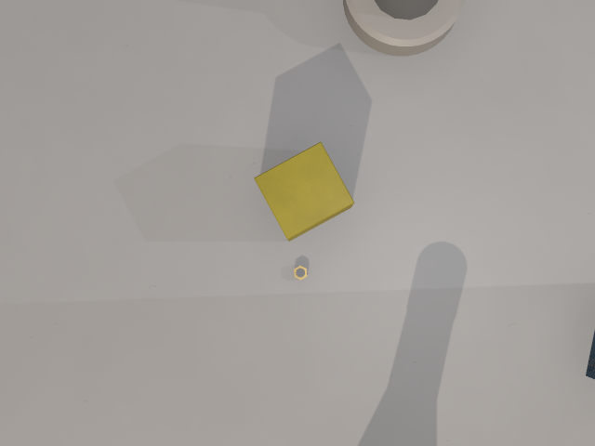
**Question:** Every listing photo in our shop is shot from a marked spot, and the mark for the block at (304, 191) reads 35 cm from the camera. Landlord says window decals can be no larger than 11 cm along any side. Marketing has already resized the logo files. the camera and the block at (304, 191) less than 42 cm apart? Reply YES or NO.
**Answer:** YES

